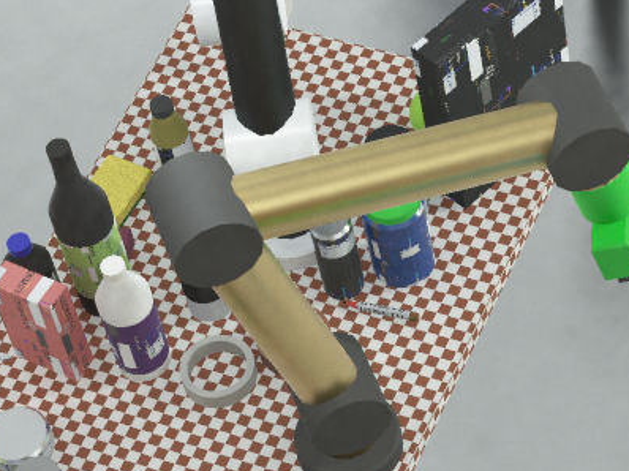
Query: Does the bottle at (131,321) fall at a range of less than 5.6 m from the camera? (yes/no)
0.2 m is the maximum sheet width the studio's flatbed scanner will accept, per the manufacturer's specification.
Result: yes
